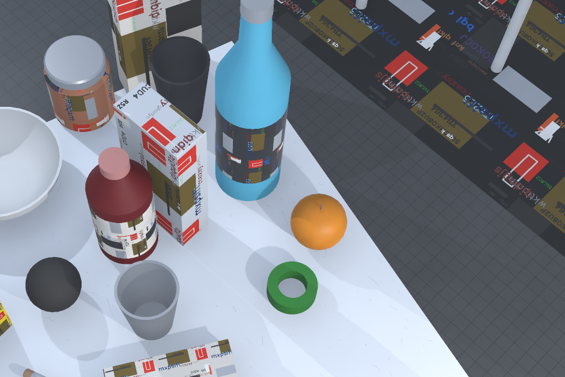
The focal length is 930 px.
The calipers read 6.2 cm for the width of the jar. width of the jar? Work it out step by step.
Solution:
Actual size ~ 6.2 cm (given)
Answer: 6.2 cm
